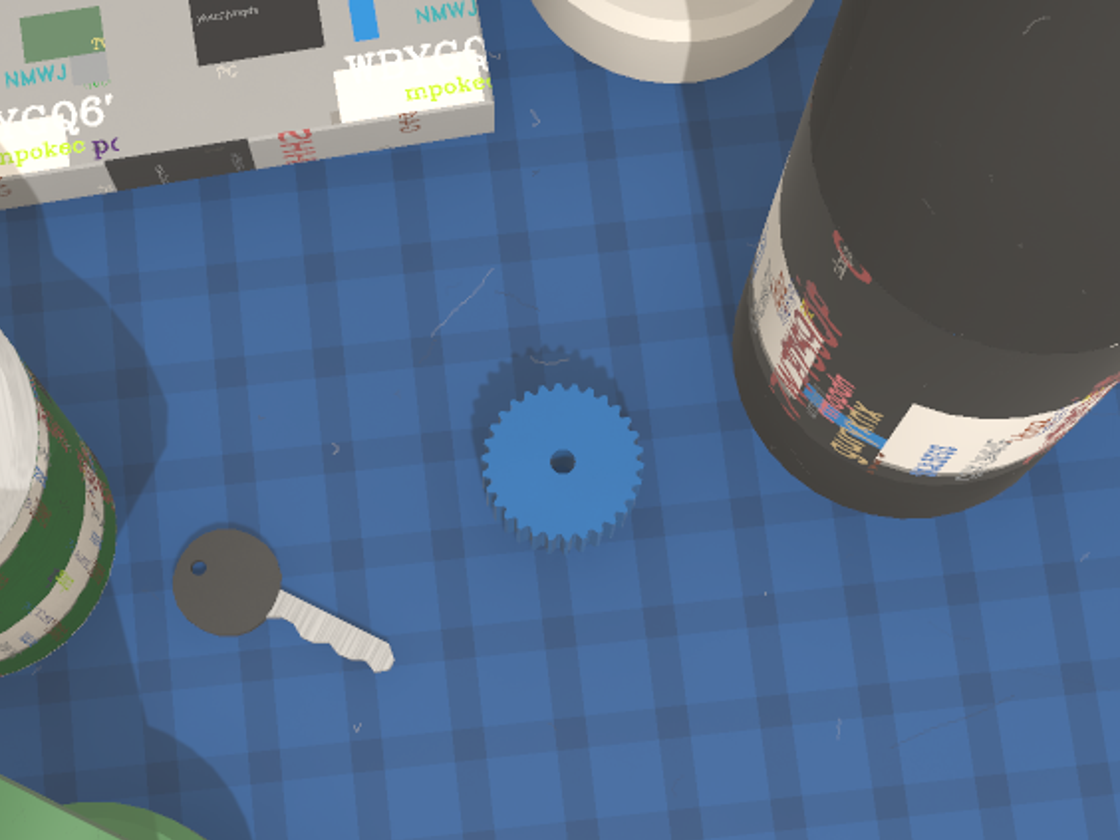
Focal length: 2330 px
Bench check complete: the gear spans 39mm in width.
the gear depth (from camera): 572mm.
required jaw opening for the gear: 39mm.
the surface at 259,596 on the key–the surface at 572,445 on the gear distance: 87mm.
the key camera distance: 580mm.
